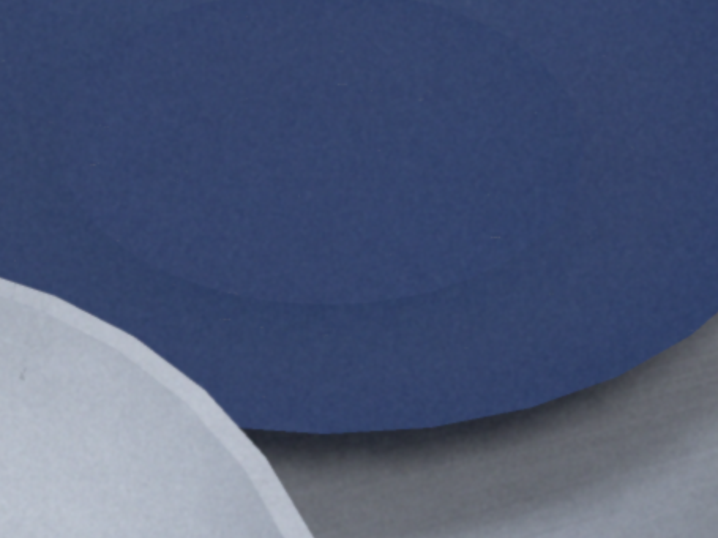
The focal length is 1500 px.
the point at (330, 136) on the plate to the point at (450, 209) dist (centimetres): 3.1
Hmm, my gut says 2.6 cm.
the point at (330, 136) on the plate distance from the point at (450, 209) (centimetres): 3.1
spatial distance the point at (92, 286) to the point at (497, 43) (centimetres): 11.3
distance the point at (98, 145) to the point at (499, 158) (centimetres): 7.7
